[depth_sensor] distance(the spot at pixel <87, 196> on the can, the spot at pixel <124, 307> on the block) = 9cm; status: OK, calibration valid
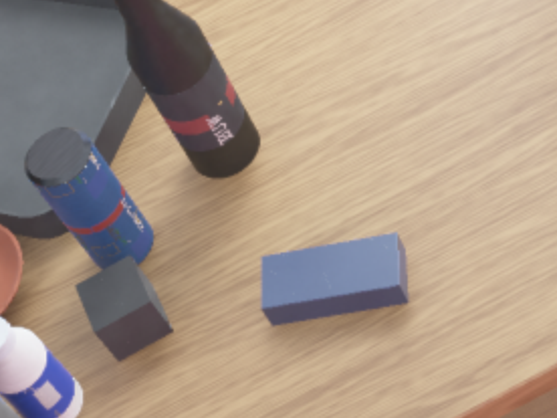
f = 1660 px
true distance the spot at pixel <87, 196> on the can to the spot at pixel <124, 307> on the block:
9cm
